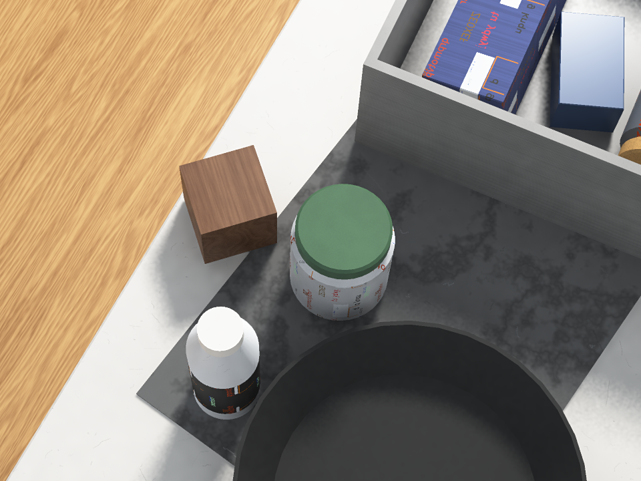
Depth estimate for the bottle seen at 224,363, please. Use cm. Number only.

91.5

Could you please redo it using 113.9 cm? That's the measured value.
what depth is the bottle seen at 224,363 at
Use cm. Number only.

113.9

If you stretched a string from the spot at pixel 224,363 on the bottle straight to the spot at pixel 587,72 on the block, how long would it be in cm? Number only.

47

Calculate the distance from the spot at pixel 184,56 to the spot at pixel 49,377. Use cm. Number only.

64.7

